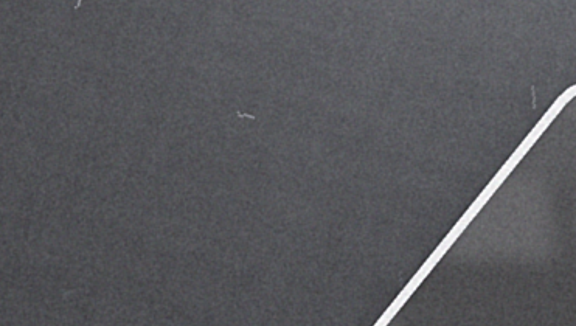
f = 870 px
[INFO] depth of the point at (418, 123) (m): 0.2
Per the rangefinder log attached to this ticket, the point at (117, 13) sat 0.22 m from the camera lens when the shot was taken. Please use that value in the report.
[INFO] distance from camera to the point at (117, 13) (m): 0.22
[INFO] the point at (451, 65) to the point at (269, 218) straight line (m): 0.06
